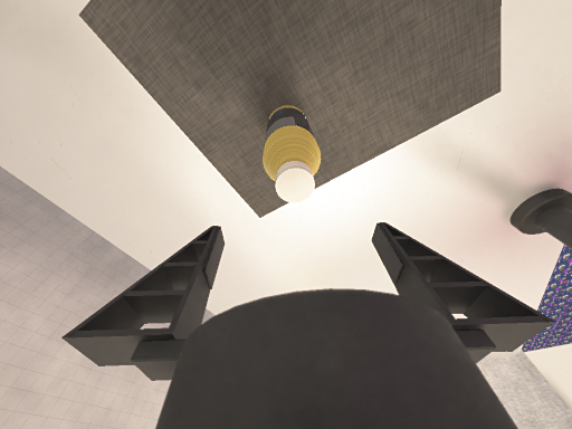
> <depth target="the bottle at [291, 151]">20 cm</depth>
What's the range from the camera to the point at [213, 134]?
About 33.8 cm
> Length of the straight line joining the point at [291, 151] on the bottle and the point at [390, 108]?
About 22.1 cm
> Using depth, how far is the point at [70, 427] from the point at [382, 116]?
About 79 cm
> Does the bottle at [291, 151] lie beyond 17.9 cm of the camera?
Yep
